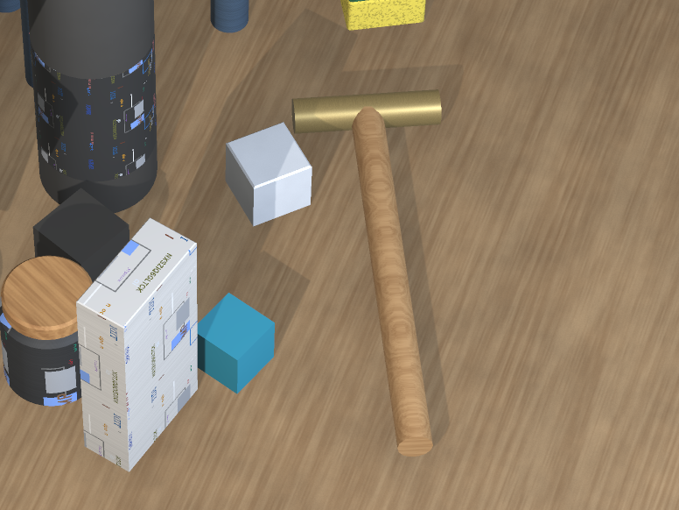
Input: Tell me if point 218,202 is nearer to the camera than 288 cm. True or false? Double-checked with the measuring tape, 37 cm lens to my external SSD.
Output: True
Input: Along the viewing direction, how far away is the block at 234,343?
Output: Around 217 cm
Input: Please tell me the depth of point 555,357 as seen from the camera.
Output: Around 222 cm
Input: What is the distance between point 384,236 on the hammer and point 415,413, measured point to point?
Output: Around 15 cm
